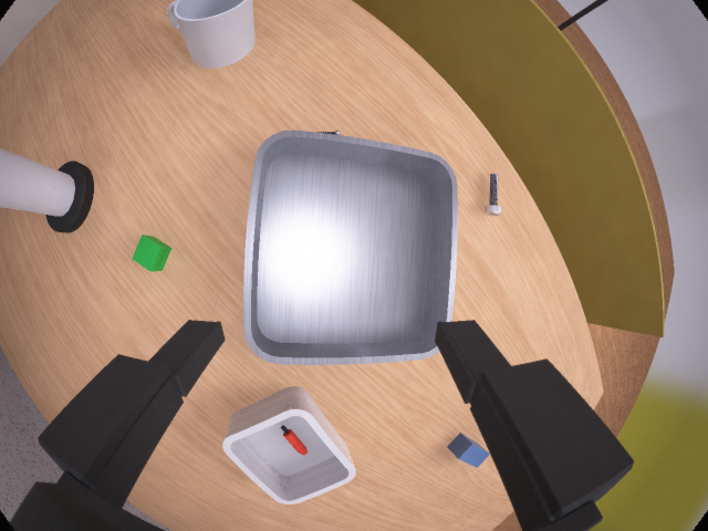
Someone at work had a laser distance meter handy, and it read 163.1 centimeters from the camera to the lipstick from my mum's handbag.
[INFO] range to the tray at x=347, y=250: 27.9 centimeters
